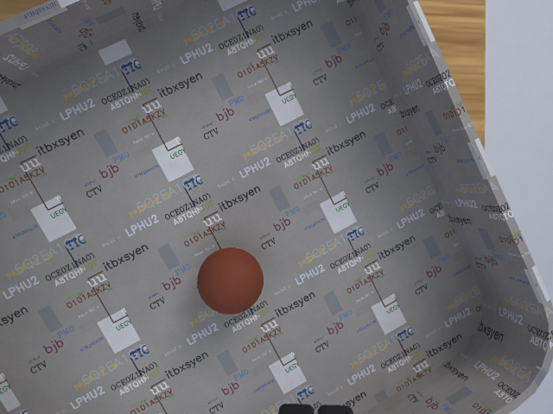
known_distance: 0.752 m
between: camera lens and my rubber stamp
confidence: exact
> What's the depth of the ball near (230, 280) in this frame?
0.21 m
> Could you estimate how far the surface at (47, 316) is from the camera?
0.231 m
